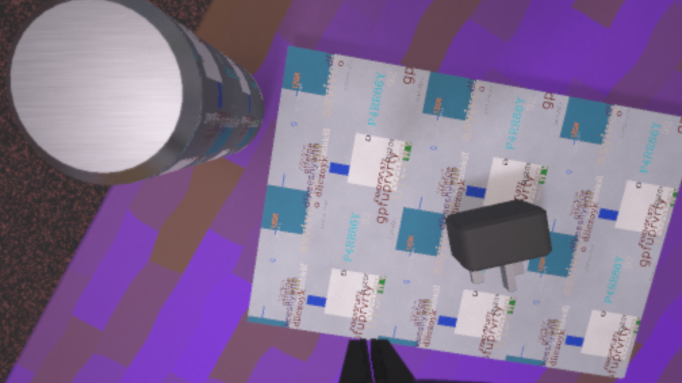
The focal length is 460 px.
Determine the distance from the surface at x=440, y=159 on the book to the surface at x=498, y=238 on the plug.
5.3 cm
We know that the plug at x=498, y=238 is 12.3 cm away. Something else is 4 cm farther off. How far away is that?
16.3 cm
